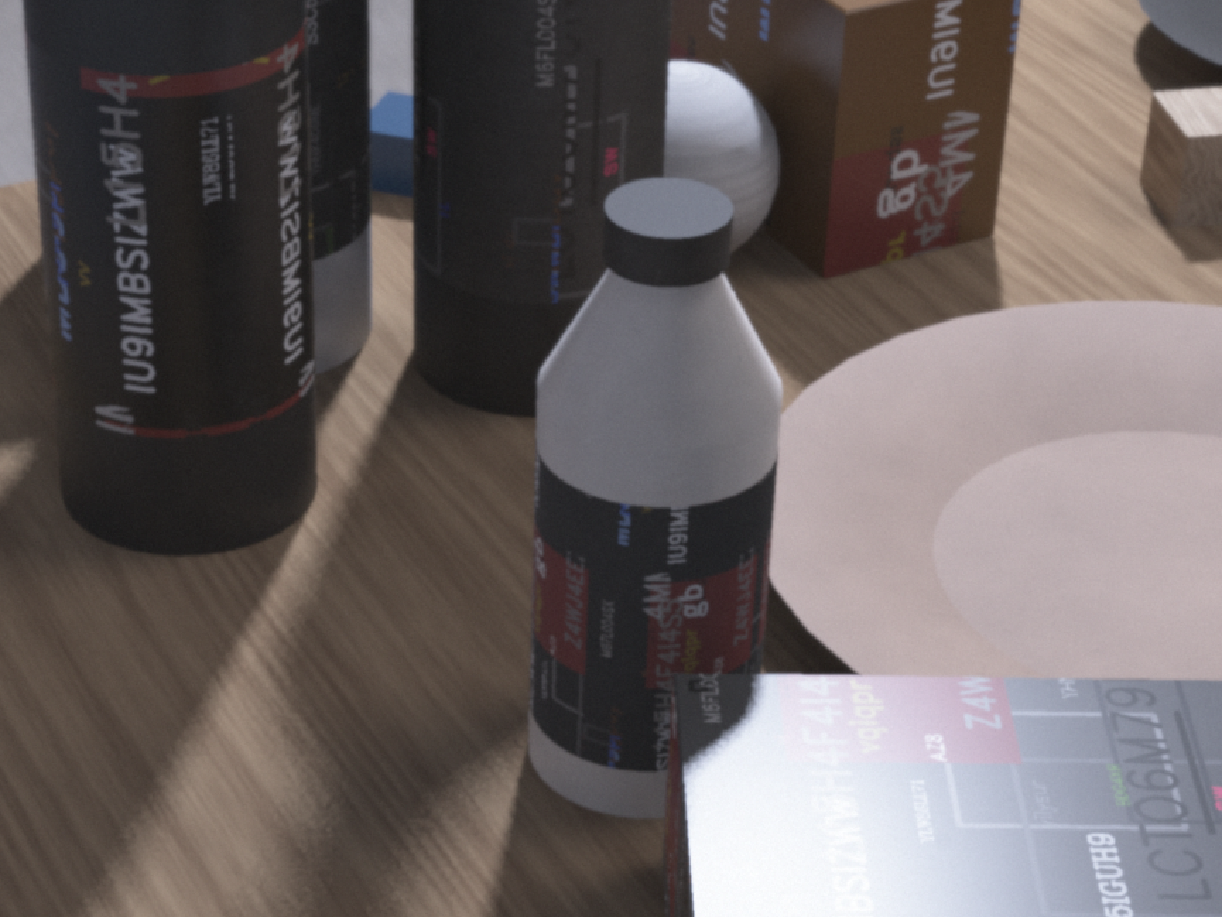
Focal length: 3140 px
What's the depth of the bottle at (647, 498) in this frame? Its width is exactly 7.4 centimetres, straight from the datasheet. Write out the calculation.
Real span ~ 7.4 cm (your figure)
Edge pixels: (534, 494), (773, 501)
Span in pixels = sqrt((773 - 534)**2 + (501 - 494)**2) = 239 px
Distance from the camera = focal length * real span / span in pixels = 3140 * 7.4 / 239 = 97.2 cm
